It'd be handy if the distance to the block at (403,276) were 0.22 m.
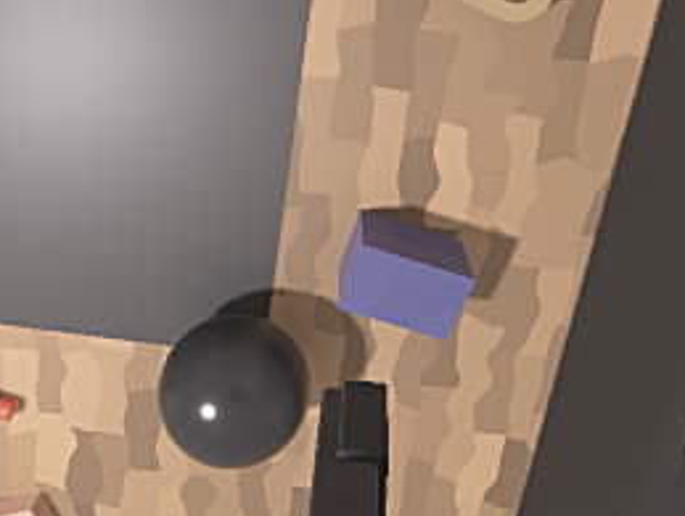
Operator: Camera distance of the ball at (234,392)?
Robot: ~0.28 m.
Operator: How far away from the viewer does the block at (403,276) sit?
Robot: ~0.283 m.
